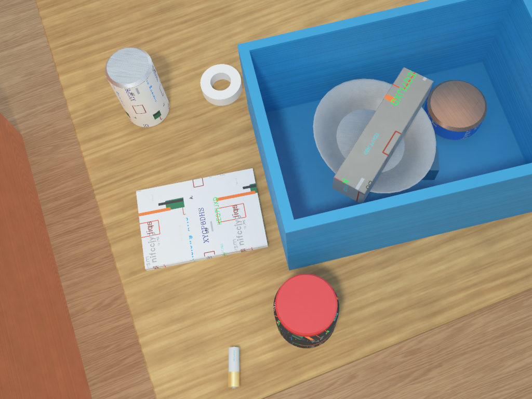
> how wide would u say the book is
Approx. 12 cm.
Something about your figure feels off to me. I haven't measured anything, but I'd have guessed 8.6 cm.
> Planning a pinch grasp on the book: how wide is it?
Approx. 12 cm.
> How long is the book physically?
Approx. 17.1 cm.
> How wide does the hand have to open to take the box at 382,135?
Approx. 4.7 cm.
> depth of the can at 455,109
Approx. 87.6 cm.
